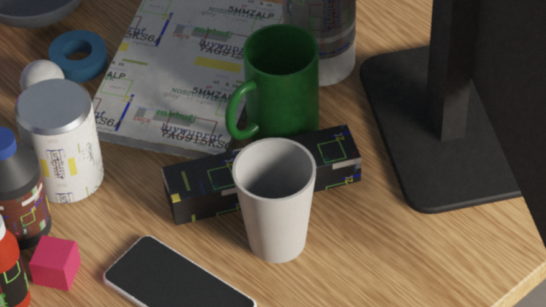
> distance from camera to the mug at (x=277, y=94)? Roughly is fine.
148 cm.
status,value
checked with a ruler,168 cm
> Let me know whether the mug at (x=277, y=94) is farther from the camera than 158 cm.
Yes.
